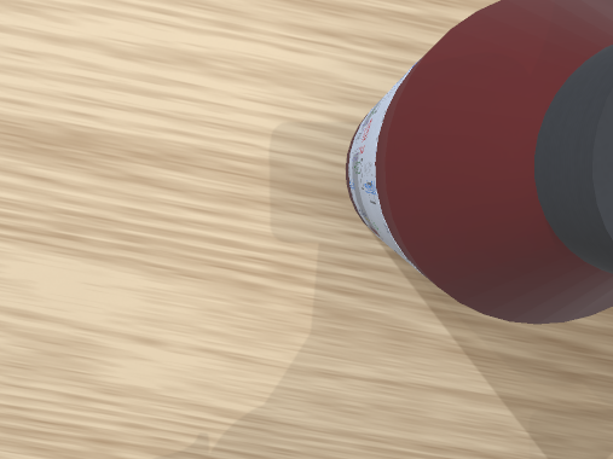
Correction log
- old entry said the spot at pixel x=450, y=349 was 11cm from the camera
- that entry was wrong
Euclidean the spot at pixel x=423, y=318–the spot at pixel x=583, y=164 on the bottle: 14.2cm
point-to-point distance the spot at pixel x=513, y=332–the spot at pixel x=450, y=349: 2.4cm
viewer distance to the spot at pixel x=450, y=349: 18.9cm
